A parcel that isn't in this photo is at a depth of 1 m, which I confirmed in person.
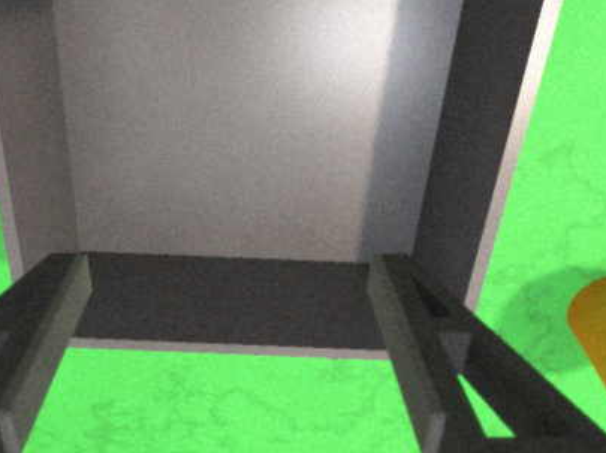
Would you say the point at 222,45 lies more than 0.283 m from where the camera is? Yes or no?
No.
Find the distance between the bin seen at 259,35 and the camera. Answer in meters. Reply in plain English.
It's 0.244 m away.
